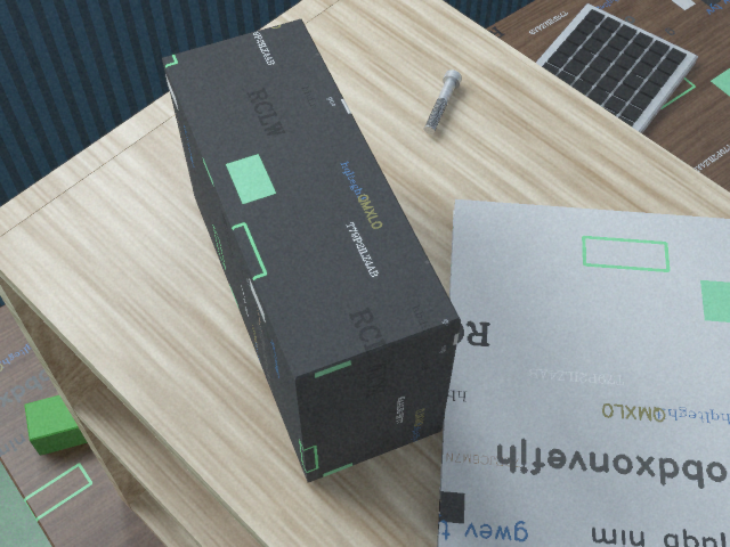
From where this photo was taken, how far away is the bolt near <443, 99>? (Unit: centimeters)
51.3 centimetres.
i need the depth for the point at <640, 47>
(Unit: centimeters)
103 centimetres.
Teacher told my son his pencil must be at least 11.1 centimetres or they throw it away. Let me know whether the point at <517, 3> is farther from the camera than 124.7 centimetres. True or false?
True.
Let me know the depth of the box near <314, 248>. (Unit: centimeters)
35.6 centimetres.
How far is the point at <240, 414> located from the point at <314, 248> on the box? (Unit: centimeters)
10.5 centimetres.
